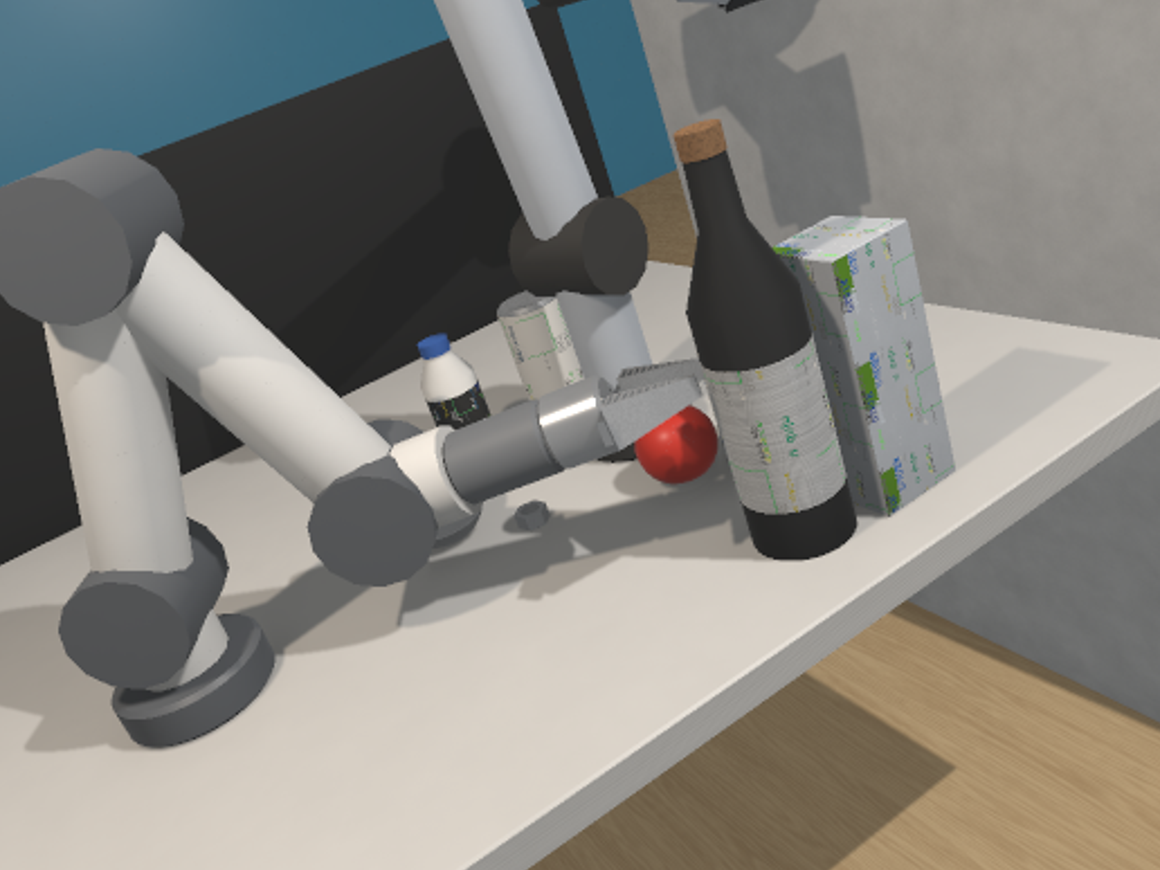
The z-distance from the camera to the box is 691 millimetres.
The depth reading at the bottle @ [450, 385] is 1000 millimetres.
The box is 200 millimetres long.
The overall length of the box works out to 200 millimetres.
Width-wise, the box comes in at 75 millimetres.
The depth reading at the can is 1026 millimetres.
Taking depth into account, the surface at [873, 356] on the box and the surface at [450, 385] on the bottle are 428 millimetres apart.
